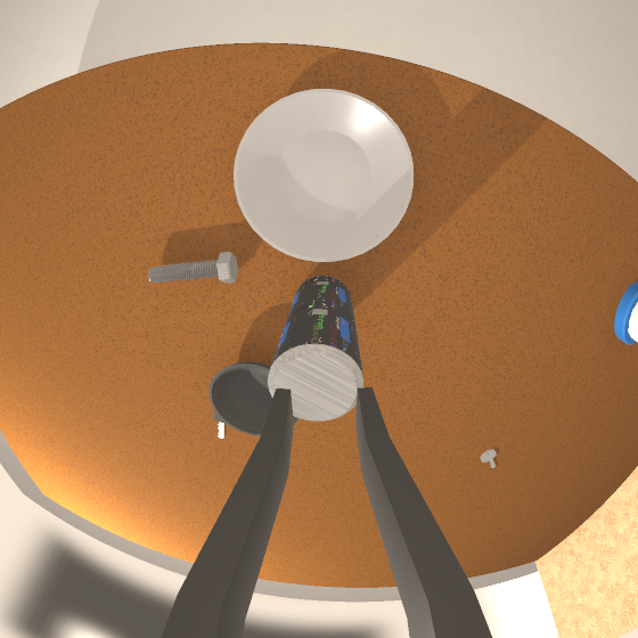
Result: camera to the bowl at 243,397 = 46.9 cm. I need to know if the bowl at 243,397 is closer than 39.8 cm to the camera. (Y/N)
N
